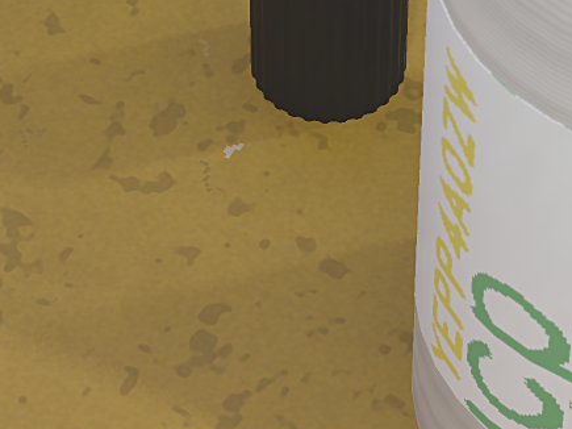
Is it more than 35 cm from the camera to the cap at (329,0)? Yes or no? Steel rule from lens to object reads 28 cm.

no

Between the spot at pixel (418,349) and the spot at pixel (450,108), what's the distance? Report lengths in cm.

3 cm

